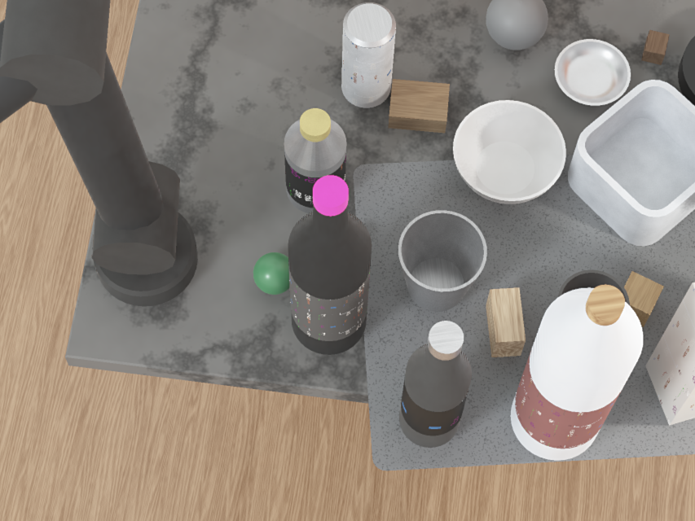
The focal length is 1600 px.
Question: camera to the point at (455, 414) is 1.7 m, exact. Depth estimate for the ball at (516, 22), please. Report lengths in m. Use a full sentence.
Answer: The distance from the camera to the ball at (516, 22) is 1.93 m.

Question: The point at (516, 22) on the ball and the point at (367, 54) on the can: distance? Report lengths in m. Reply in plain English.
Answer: Straight-line distance, the point at (516, 22) on the ball to the point at (367, 54) on the can: 0.21 m.

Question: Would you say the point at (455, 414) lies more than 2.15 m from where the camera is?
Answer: nope

